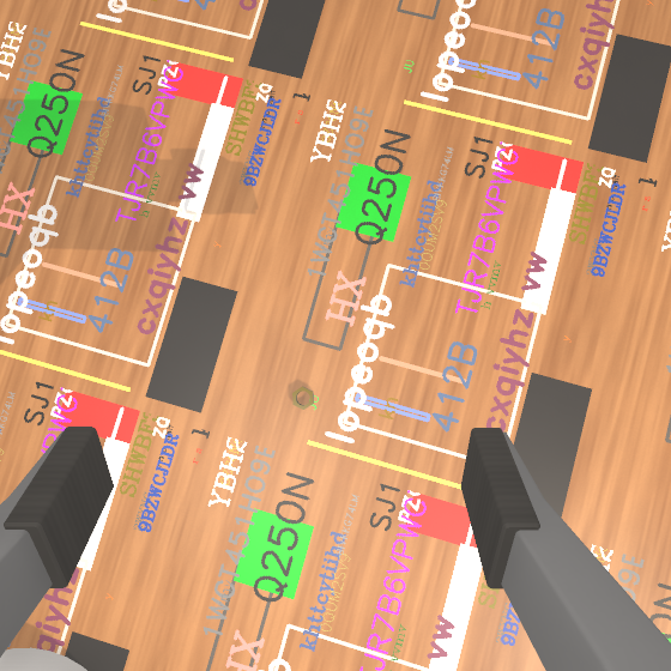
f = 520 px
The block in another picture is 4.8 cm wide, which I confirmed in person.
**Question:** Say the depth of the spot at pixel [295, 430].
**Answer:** roughly 25.2 cm

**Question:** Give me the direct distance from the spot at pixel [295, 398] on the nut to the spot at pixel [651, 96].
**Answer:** roughly 23.1 cm

